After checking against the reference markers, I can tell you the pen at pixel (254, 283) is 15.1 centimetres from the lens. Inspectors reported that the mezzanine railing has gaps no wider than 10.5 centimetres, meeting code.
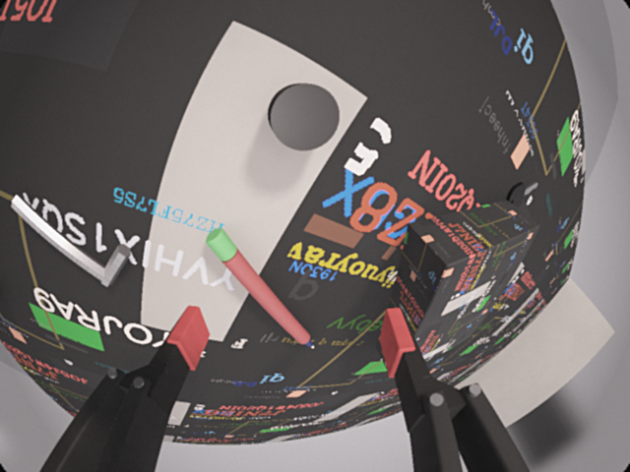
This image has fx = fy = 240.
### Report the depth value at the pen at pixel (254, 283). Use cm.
15.1 centimetres

